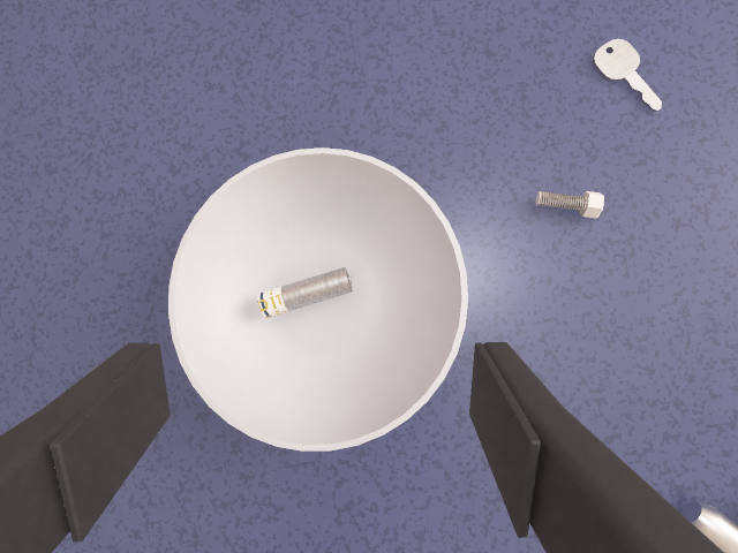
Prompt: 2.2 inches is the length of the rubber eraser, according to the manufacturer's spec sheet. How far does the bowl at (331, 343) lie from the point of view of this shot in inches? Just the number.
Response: 10

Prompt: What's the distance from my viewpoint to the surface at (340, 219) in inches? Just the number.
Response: 10

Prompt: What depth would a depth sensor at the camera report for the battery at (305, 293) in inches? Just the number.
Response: 9

